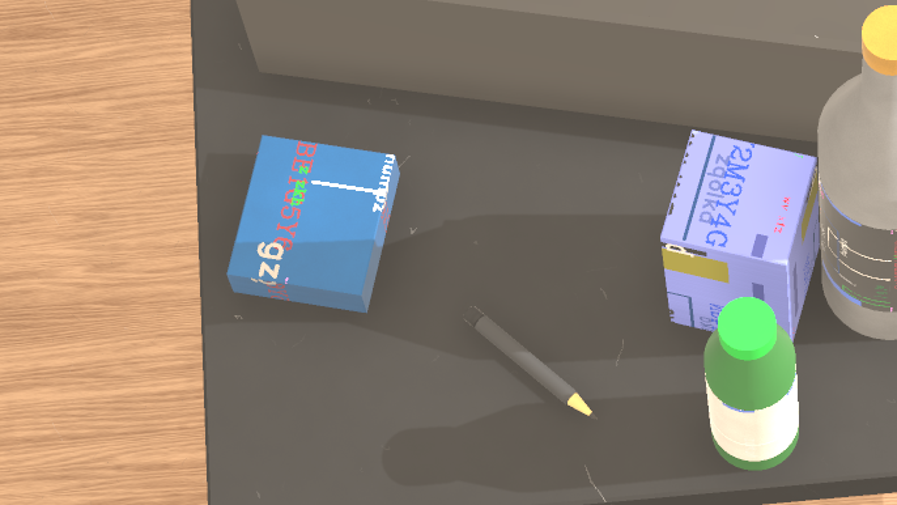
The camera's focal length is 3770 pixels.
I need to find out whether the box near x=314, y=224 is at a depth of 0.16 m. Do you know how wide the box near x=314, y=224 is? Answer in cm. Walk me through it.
Distance from the camera ≈ 213.3 cm
Endpoints: (244, 206), (384, 239)
Size in pixels = √((384 − 244)² + (239 − 206)²) = 144 px
Physical size = distance from the camera × size in pixels / focal length = 213.3 × 144 / 3770 = 8.1 cm
